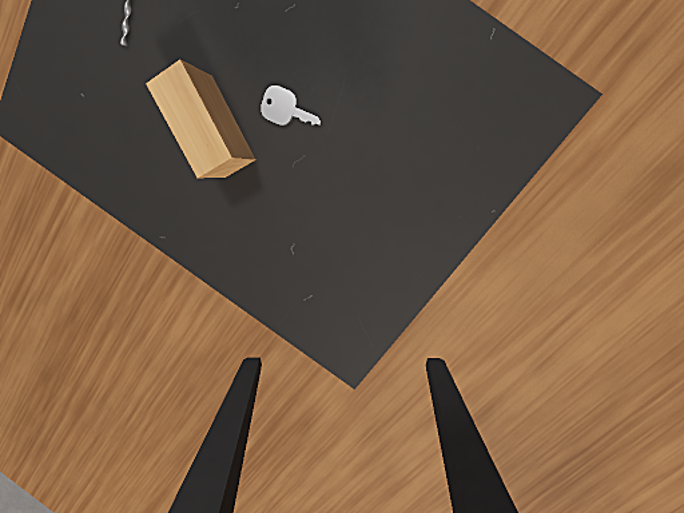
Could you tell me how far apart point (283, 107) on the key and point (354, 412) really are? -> around 235 millimetres
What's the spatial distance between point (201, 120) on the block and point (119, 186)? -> around 108 millimetres
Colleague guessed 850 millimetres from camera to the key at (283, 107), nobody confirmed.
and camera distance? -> around 234 millimetres
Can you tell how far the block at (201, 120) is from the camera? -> around 212 millimetres
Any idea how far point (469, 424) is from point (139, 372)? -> around 302 millimetres
